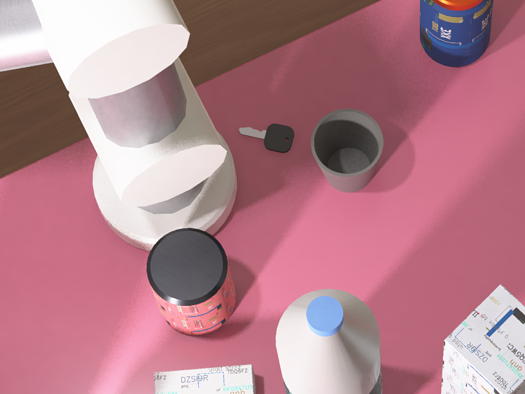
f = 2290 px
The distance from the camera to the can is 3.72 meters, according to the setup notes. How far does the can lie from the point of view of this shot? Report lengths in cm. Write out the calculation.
Depth = 372.0 cm (as stated)
So the depth is 372.0 cm.
